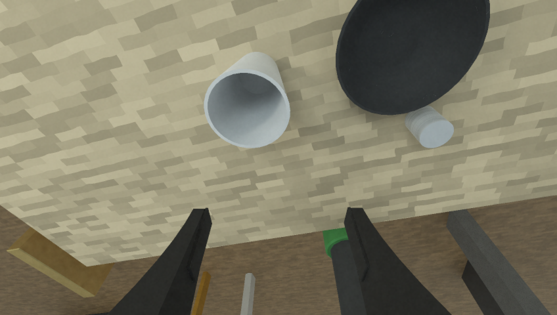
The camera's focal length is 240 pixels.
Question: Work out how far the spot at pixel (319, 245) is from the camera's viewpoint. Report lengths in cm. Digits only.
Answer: 173.8

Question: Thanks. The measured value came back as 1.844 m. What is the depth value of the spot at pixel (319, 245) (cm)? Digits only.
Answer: 184.4

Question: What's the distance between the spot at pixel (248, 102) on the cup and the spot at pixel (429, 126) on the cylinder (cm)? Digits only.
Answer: 22.6

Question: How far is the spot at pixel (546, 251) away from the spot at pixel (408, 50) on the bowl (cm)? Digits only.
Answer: 262.3

